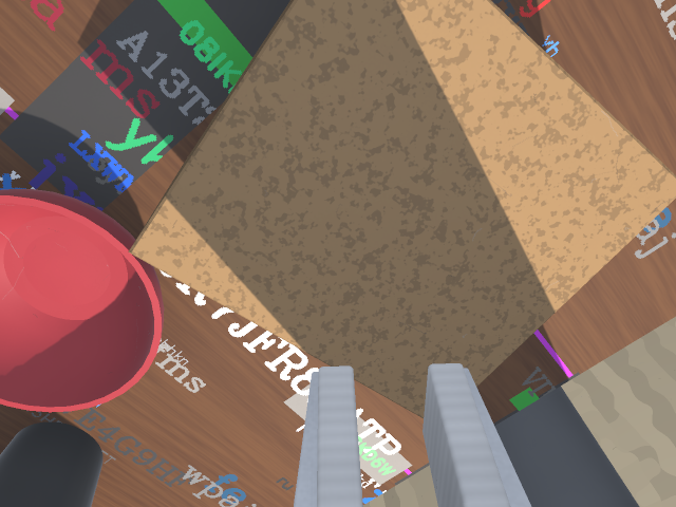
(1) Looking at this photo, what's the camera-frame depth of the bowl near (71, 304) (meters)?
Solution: 0.264 m
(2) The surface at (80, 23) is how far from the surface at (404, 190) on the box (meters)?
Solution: 0.151 m
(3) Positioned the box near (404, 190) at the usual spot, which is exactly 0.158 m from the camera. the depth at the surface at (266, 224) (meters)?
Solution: 0.16 m
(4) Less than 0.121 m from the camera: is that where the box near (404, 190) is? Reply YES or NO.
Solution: NO
